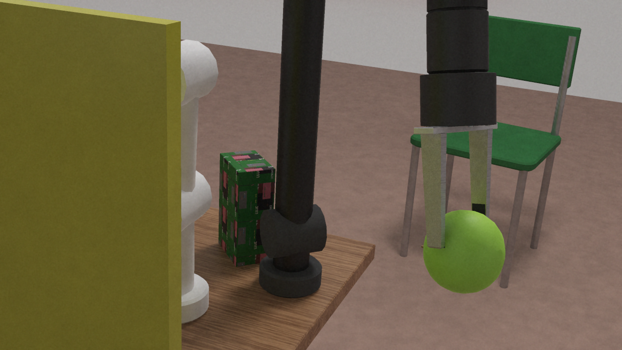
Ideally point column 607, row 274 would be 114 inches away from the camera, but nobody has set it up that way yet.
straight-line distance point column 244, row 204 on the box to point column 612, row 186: 113 inches.
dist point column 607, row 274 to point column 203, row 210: 82 inches.
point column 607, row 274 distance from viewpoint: 106 inches.
